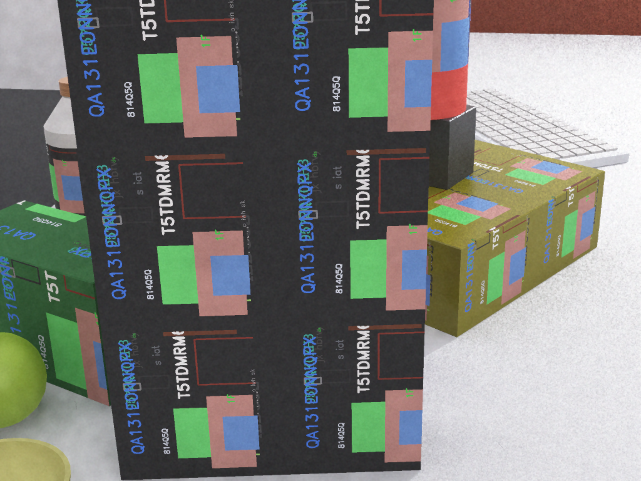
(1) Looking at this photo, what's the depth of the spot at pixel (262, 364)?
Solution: About 0.549 m.
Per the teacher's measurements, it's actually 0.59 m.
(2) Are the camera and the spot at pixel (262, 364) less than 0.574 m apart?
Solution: Nope.
